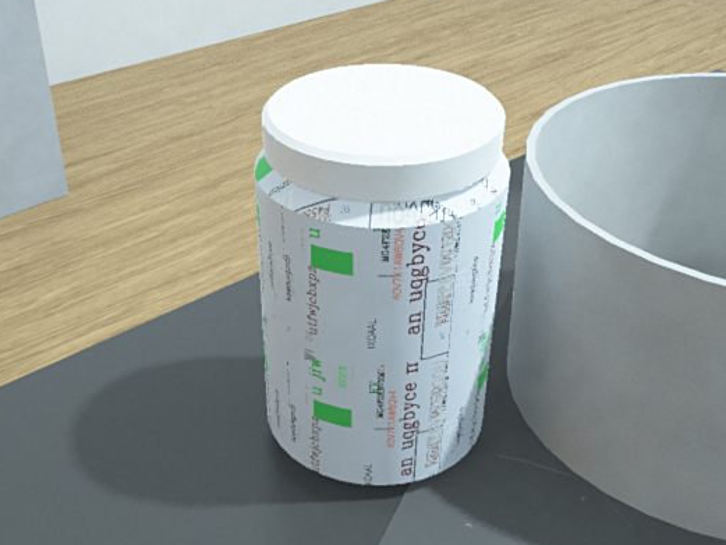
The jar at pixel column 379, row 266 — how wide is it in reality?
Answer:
Somewhere near 0.075 m.
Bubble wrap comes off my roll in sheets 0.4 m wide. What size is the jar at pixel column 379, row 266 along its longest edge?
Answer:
Probably 0.141 m.
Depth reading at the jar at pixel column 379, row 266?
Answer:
I'd estimate 0.275 m.
